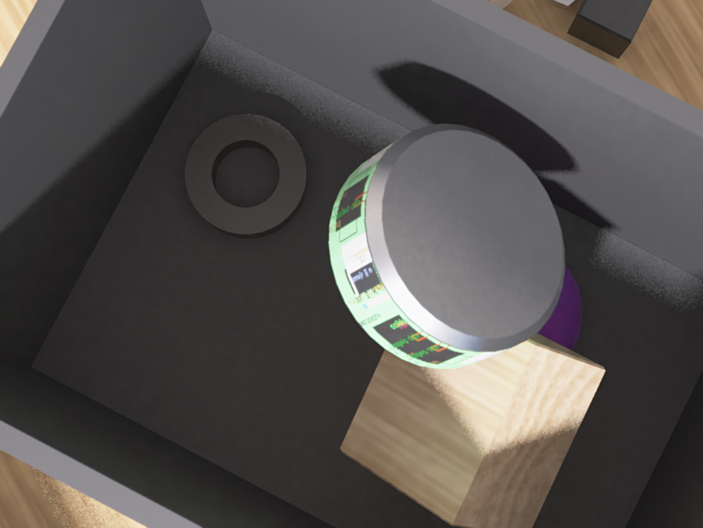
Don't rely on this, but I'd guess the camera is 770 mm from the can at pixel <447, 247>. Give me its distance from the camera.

479 mm

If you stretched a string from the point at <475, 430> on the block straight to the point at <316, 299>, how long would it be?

159 mm

